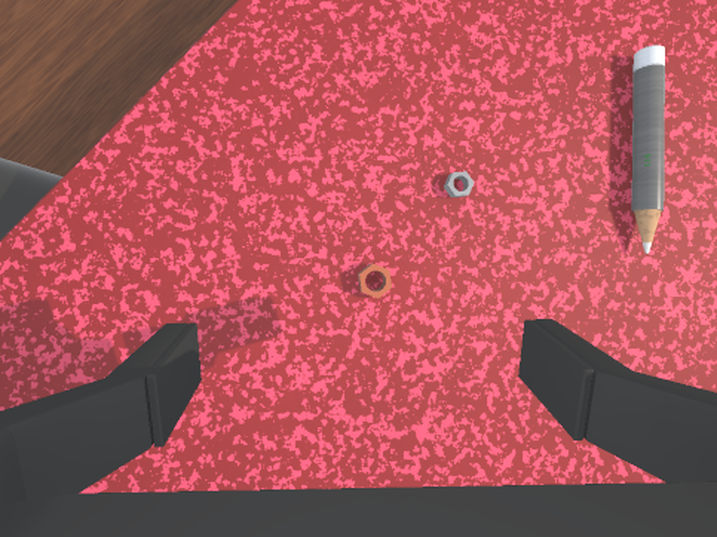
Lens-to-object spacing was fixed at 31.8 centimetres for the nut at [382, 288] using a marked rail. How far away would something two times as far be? It works out to 63.6 centimetres.
